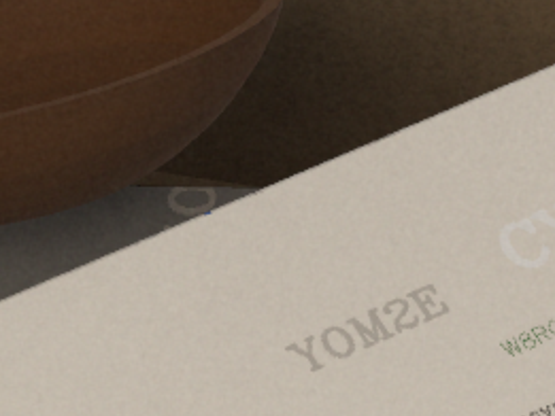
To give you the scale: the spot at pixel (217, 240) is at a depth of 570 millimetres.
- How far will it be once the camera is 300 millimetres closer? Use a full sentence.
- It works out to 270 millimetres.
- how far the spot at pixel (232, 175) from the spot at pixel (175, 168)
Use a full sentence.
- The spot at pixel (232, 175) and the spot at pixel (175, 168) are 8 millimetres apart.
